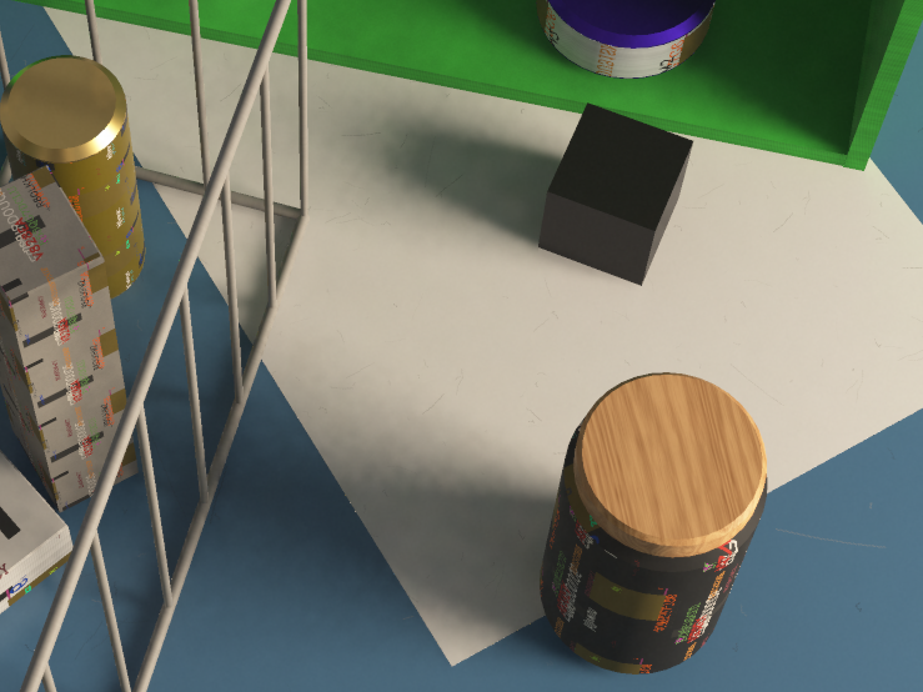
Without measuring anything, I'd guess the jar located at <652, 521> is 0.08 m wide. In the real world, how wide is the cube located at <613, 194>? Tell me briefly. The cube located at <613, 194> measures 0.056 m across.
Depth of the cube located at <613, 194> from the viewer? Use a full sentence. Measured from the camera, the cube located at <613, 194> is 1.082 m away.
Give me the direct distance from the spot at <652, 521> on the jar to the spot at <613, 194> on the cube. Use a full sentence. The 3D distance between the spot at <652, 521> on the jar and the spot at <613, 194> on the cube comes to 0.217 m.
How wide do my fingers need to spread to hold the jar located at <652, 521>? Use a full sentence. The span of the jar located at <652, 521> from edge to edge is 0.076 m.
